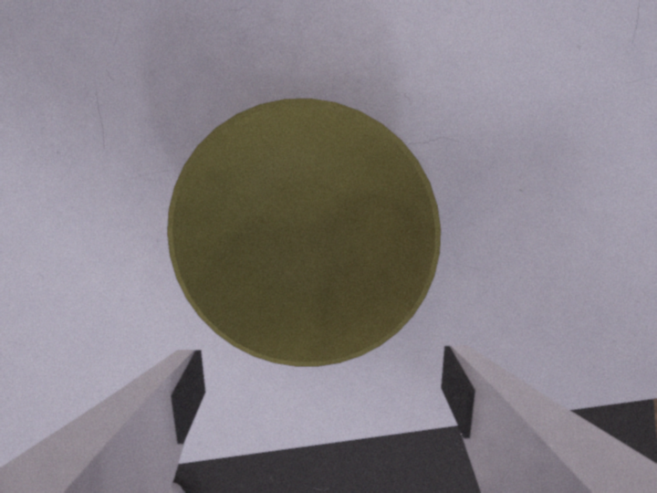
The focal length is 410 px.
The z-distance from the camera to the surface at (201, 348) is 28.4 cm.
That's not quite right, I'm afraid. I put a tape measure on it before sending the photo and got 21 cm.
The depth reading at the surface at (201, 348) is 21 cm.
